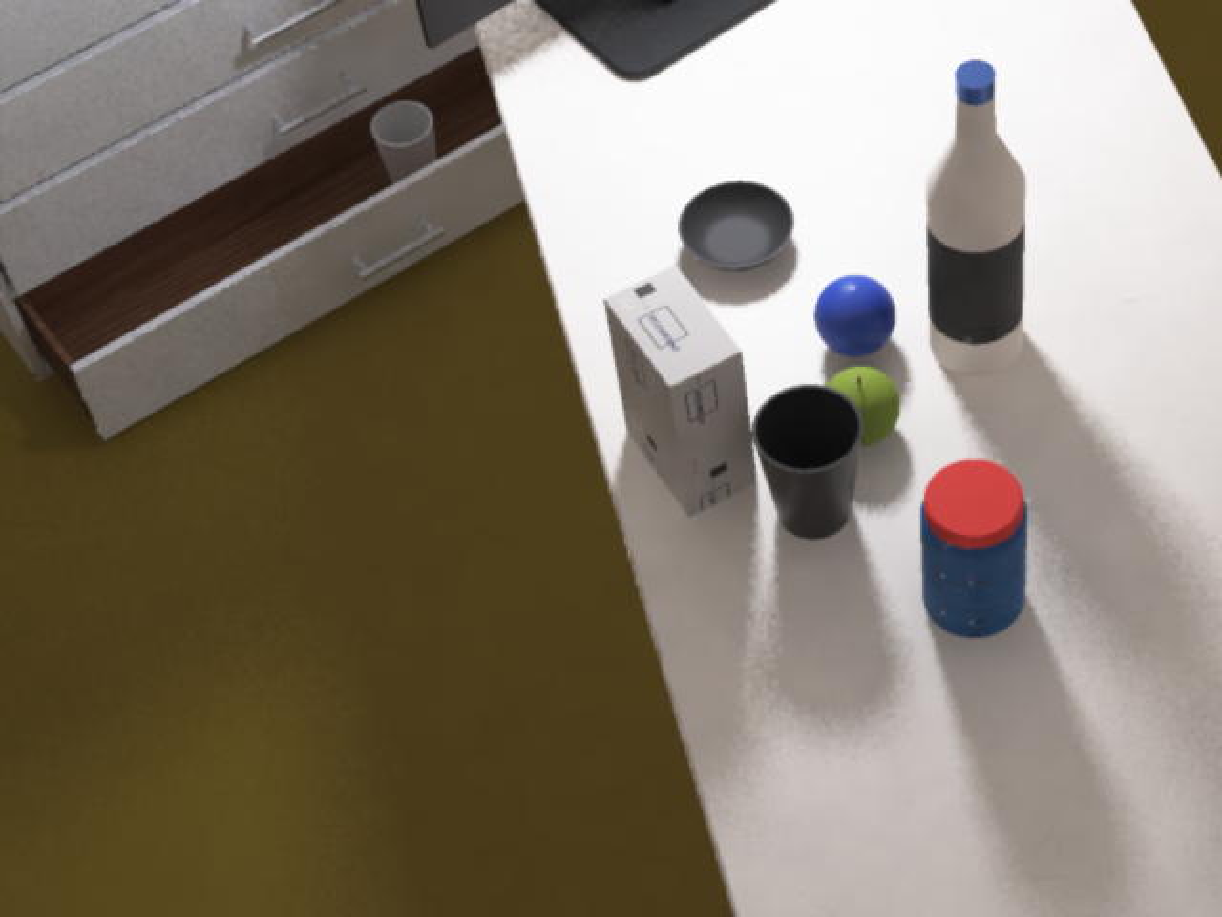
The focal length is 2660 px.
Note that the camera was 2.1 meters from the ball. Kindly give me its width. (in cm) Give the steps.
Depth = 210.0 cm (from the question)
Edge pixels: (825, 344), (883, 286)
Apparent span = √((883 - 825)² + (344 - 286)²) = 82 px
Physical span = depth · apparent span / focal length = 210.0 · 82 / 2660 = 6.5 cm
